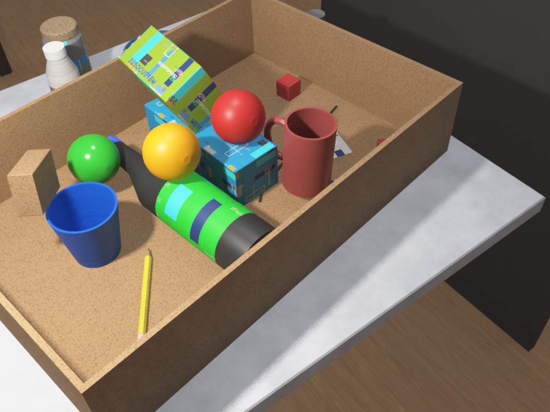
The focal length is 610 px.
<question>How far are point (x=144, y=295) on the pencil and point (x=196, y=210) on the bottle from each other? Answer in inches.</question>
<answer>~4.6 in</answer>
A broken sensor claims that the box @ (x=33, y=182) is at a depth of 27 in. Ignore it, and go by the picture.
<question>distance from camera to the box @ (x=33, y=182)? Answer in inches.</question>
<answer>~26.6 in</answer>
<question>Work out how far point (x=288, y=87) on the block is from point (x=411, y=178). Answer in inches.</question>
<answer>~10 in</answer>
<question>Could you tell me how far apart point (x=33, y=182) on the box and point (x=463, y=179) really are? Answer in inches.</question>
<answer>~22 in</answer>
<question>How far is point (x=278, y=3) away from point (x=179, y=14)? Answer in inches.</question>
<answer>~61.8 in</answer>
